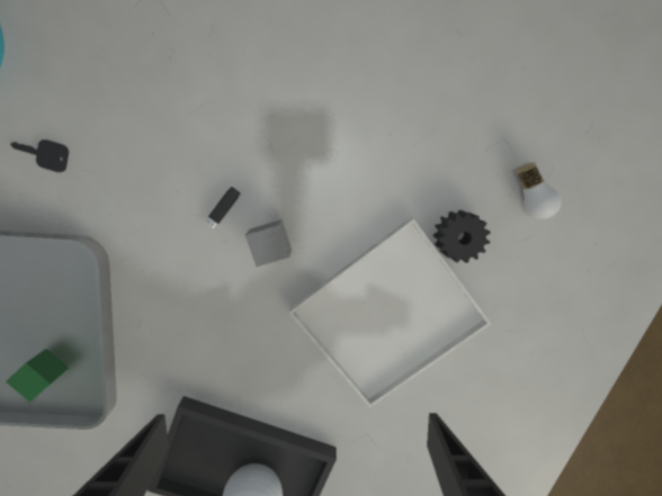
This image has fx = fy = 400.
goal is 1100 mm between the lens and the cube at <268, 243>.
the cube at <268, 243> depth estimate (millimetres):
333
